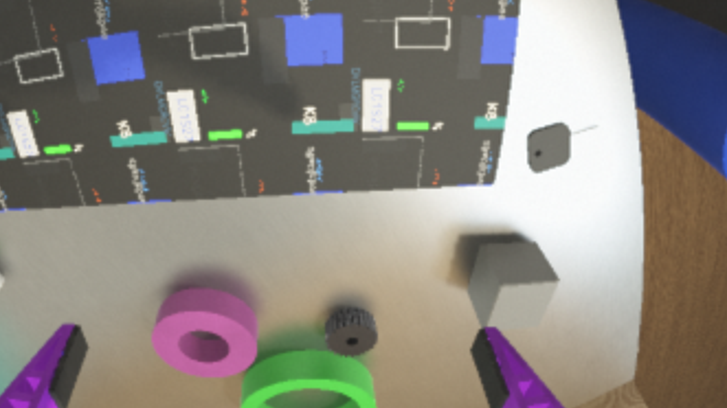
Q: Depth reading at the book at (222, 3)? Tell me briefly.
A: That's 14.7 cm.
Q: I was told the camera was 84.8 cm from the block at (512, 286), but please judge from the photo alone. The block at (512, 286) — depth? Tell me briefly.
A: The camera is 24.2 cm from the block at (512, 286).
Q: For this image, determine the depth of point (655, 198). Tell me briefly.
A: 131.4 cm, roughly.
